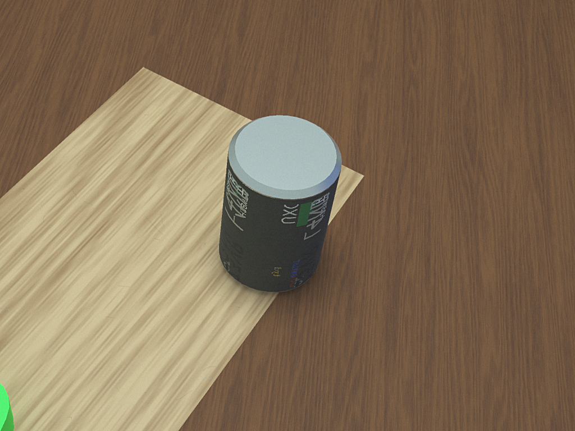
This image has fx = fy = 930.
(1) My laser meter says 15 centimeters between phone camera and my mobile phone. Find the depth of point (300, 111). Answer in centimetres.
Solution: 78.5
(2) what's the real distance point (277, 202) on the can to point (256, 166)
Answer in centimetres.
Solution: 2.7
